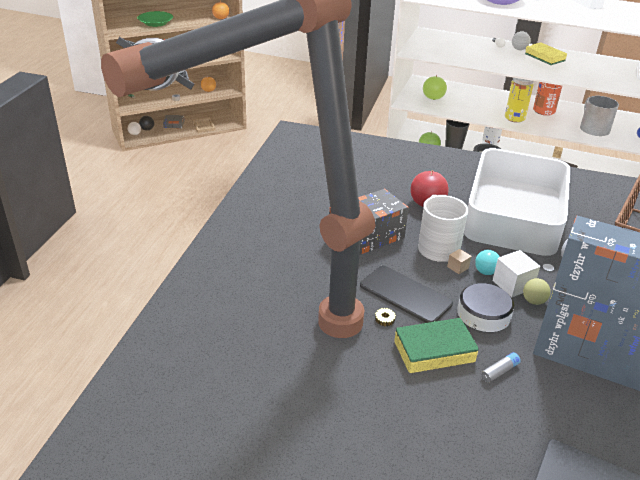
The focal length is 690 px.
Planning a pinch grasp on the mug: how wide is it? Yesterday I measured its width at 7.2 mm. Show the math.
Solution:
7.2 mm can't be right, so I'll go by the picture.
Depth ≈ 119.6 cm
Edge pixels: (421, 225), (463, 232)
Apparent size = √((463 − 421)² + (232 − 225)²) = 43 px
Actual size = depth × apparent size ÷ focal length = 119.6 × 43 ÷ 690 = 7.5 cm
